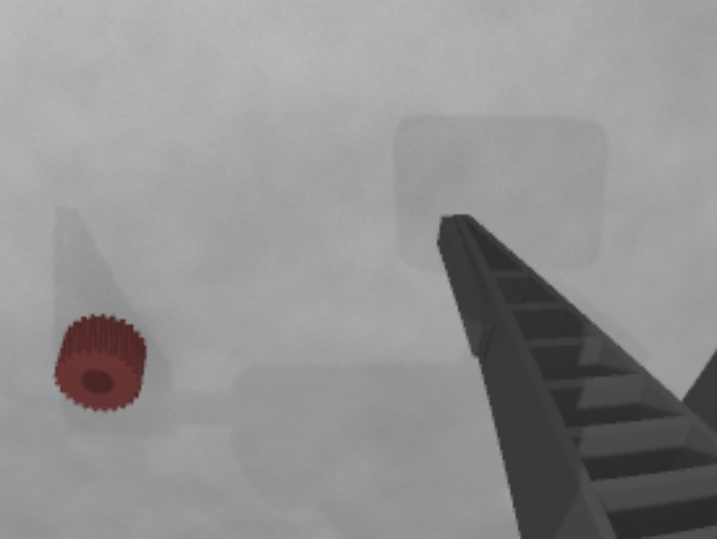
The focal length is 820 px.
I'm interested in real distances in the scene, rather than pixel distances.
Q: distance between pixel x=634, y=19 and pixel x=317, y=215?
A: 9.7 cm
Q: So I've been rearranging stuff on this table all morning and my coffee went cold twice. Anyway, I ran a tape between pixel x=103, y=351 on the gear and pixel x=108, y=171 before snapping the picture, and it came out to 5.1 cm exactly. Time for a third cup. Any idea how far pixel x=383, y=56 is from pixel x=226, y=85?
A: 3.8 cm
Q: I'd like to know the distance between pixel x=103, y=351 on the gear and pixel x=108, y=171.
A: 5.1 cm
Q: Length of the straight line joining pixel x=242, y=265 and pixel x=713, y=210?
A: 13.9 cm
